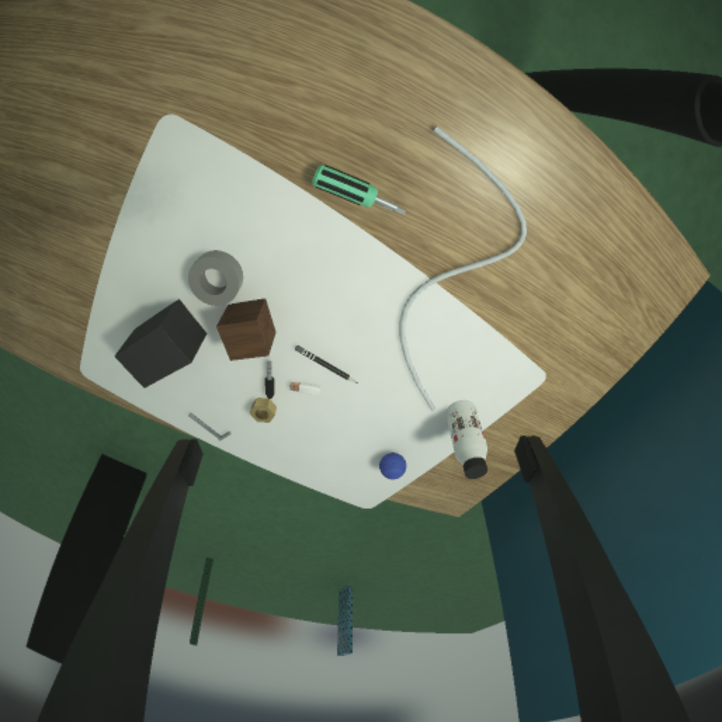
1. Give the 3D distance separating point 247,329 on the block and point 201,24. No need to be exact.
around 32 centimetres
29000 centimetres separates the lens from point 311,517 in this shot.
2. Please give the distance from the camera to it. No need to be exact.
29000 centimetres can't be right. It looks like about 230 centimetres.
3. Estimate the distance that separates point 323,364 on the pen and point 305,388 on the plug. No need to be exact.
around 5 centimetres
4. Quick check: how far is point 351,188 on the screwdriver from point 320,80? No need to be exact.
around 11 centimetres
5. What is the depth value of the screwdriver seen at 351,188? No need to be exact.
around 33 centimetres
